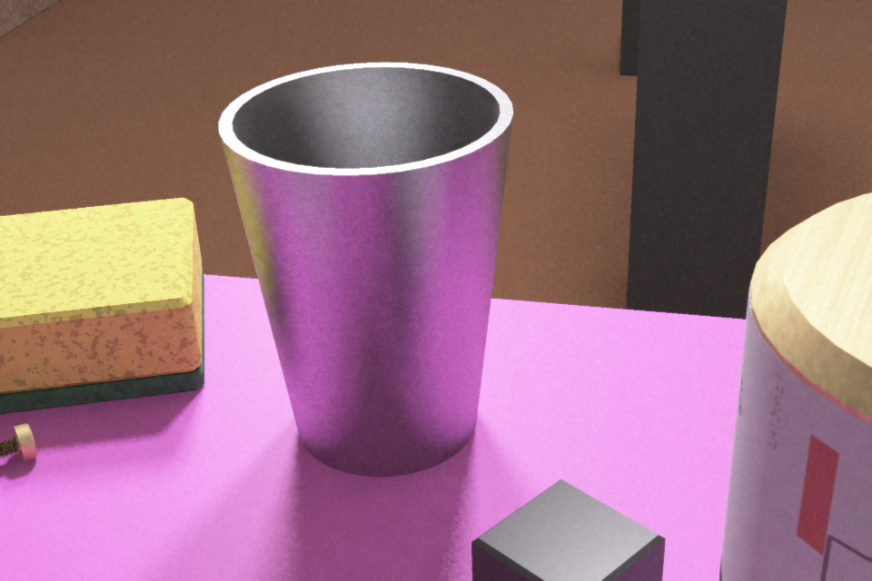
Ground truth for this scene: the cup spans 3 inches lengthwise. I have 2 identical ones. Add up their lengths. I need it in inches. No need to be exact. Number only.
6
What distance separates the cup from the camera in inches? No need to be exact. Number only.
8
